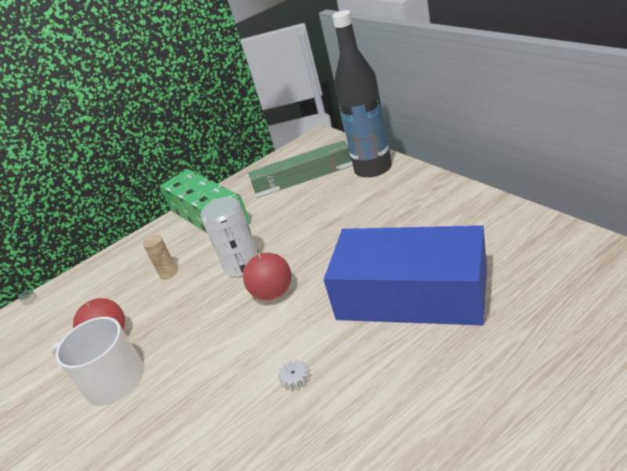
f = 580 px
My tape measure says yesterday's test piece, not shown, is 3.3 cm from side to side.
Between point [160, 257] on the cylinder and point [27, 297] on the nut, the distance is 27.3 cm.
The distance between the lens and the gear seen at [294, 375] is 75 cm.
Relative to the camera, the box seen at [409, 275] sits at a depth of 74.9 cm.
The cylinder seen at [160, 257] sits 98 cm from the camera.
